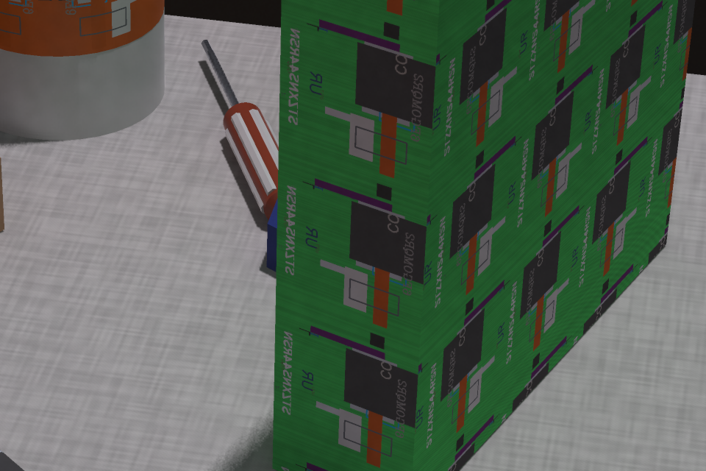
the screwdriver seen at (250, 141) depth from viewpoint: 1.04m.
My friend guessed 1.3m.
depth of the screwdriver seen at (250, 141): 1.04m.
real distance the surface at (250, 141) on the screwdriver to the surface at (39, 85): 0.09m.
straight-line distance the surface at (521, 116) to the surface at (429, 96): 0.07m.
